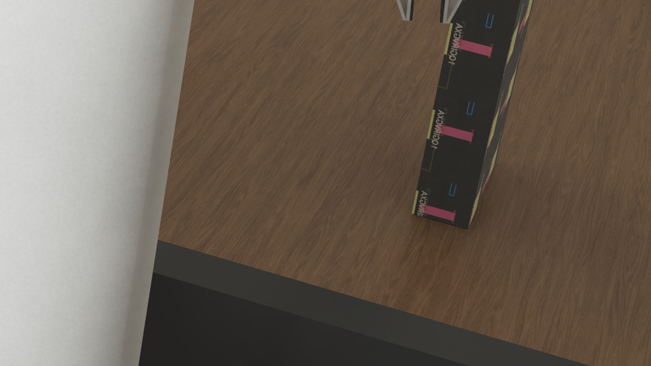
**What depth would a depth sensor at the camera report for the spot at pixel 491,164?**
Around 2.657 metres.

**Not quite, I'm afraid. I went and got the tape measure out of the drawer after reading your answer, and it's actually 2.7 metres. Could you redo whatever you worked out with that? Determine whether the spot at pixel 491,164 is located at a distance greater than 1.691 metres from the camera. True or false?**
True.

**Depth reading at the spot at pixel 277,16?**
Around 3.191 metres.

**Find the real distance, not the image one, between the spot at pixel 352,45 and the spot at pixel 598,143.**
Around 0.567 metres.

